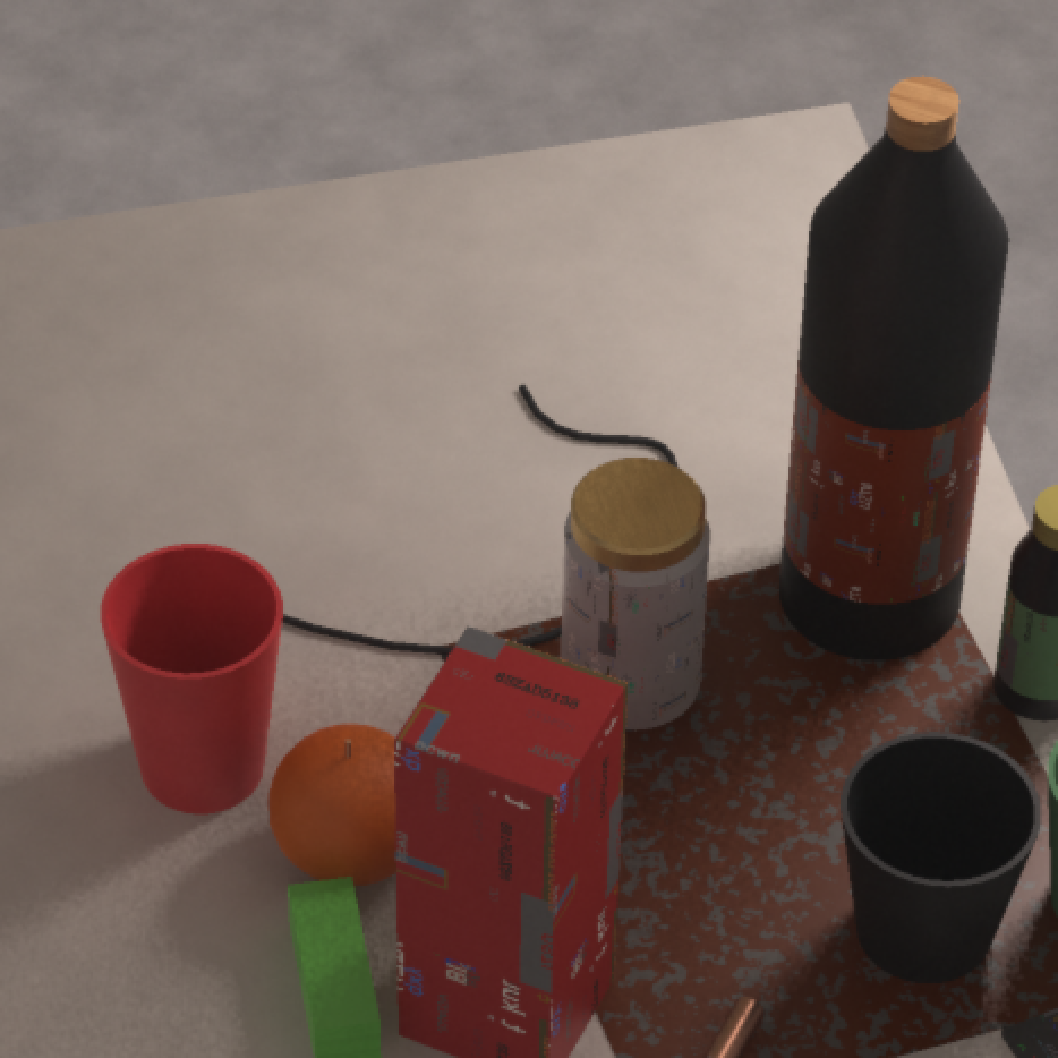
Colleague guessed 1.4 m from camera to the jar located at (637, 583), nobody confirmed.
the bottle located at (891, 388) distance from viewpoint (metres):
1.9
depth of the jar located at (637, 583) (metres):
2
